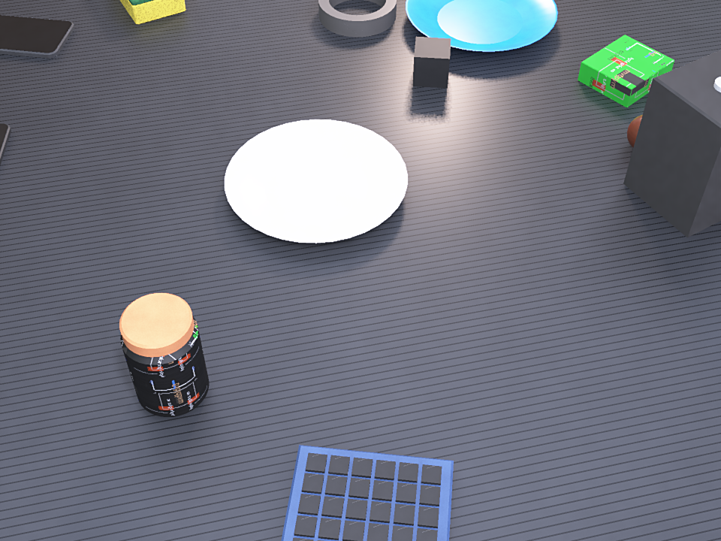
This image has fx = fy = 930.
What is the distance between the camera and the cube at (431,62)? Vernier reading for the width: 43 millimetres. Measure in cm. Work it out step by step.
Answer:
Actual span = 4.3 cm, as given
Opposite edges: (413, 61), (449, 63)
Apparent span = sqrt((449 - 413)^2 + (63 - 61)^2) = 36 px
Depth = focal length * actual span / apparent span = 930 * 4.3 / 36 = 111.1 cm
